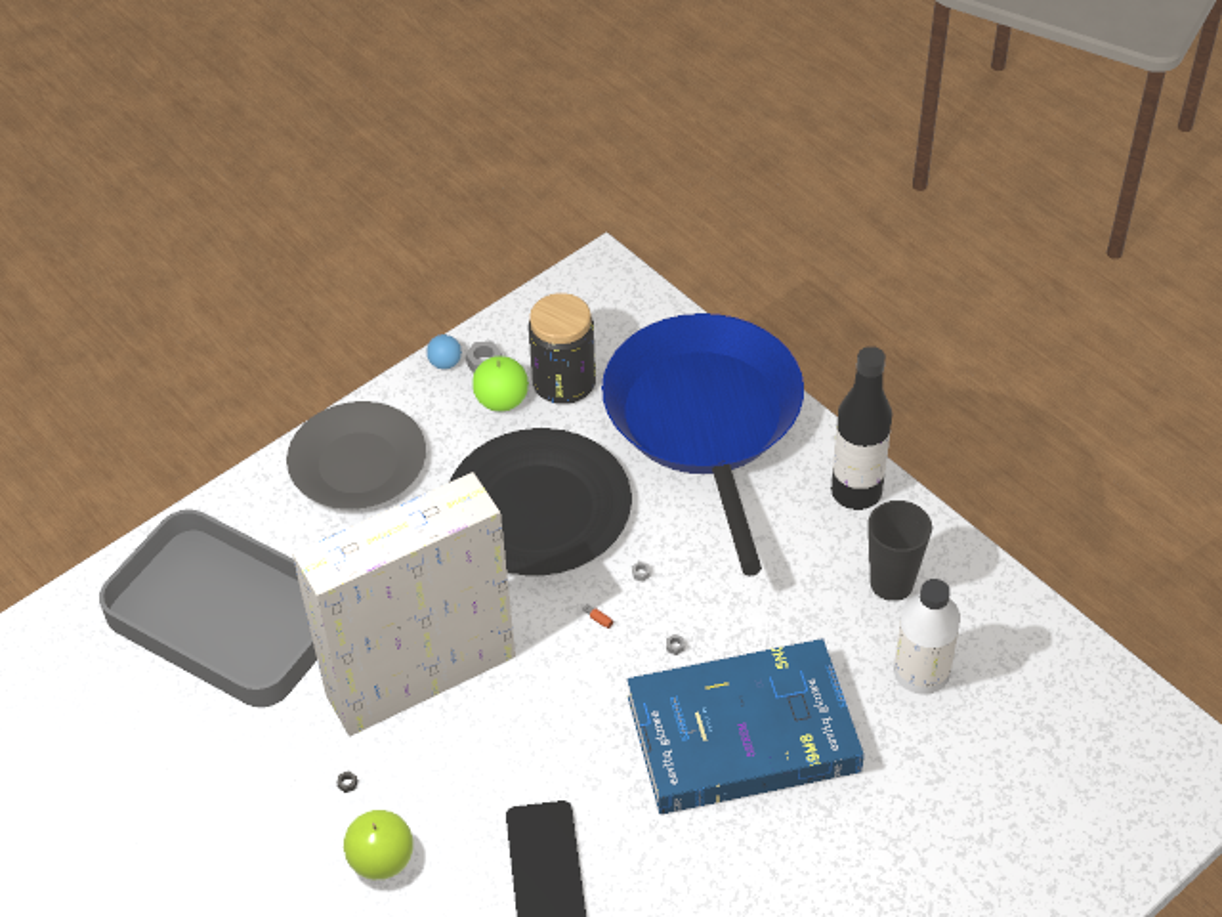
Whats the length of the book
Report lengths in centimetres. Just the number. 22
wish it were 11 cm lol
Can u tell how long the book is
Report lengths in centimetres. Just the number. 22
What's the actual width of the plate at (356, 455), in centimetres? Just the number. 16
